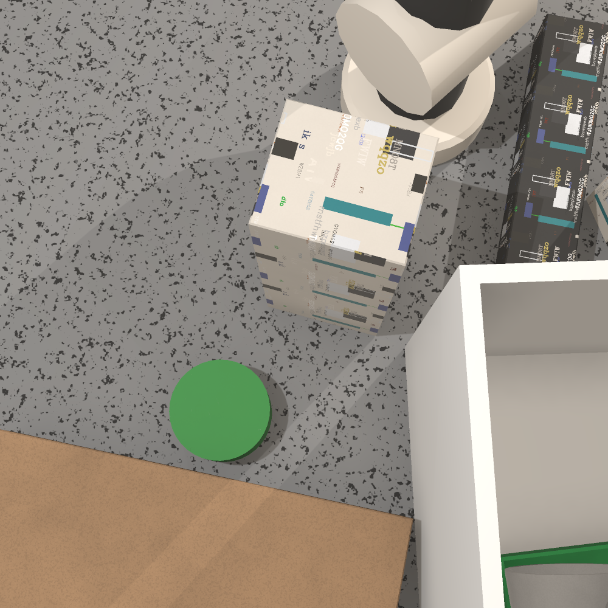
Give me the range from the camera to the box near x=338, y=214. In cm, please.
About 40.7 centimetres.

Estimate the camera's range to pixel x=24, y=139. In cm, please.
About 61.8 centimetres.

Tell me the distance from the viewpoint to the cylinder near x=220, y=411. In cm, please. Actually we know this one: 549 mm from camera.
54.9 centimetres.

